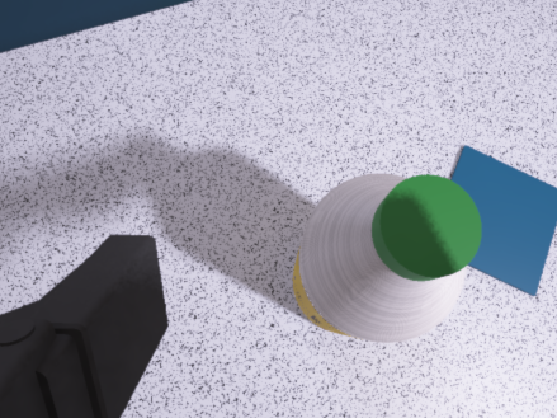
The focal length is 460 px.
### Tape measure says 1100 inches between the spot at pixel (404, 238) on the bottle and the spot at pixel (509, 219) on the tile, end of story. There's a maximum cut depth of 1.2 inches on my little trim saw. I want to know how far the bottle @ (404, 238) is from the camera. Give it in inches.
4.9 inches

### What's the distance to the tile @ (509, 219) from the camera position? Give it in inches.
12.9 inches

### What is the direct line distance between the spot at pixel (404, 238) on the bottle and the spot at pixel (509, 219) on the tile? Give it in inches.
It looks closer to 9.7 inches, so I'd double-check that 1100 inches.

